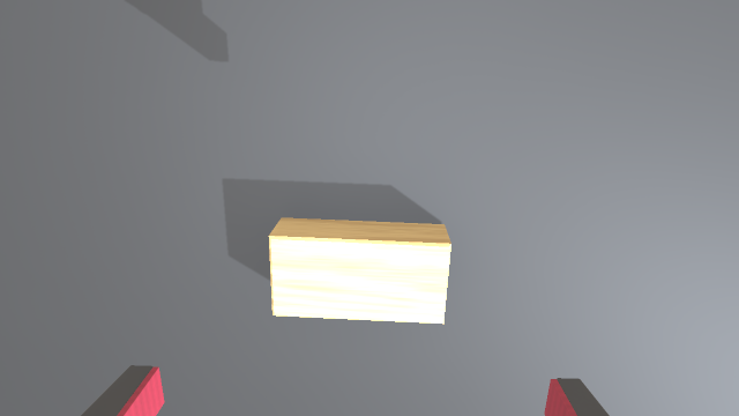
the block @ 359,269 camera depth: 19.2 cm.
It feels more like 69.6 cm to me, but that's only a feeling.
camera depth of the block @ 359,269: 19.2 cm.
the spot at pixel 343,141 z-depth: 20.1 cm.
